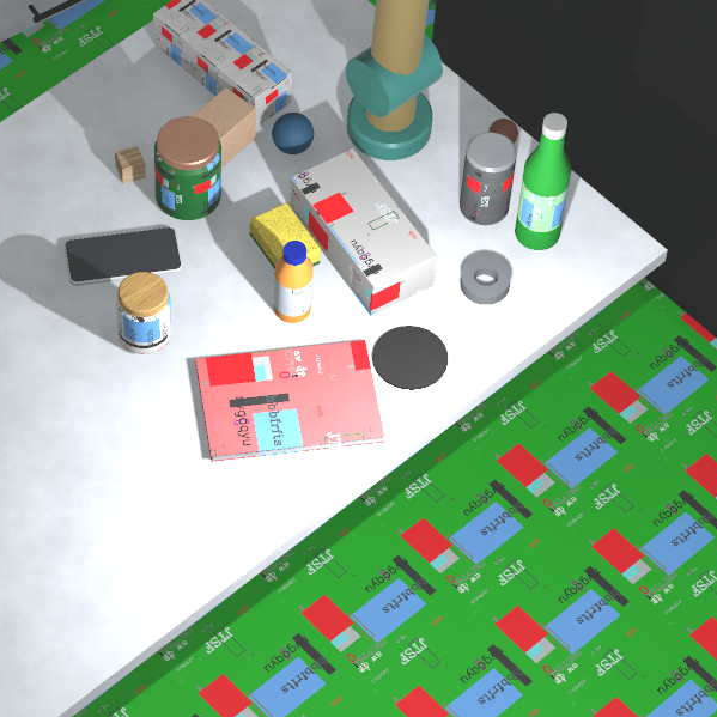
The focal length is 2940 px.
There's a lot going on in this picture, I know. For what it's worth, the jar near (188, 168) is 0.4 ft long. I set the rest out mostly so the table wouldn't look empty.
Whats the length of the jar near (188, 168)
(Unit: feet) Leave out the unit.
0.4

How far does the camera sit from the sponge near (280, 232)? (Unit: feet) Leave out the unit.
11.1

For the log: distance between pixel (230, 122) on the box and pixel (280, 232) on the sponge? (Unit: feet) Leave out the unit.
0.5

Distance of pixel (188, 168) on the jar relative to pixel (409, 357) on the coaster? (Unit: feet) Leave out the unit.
1.1

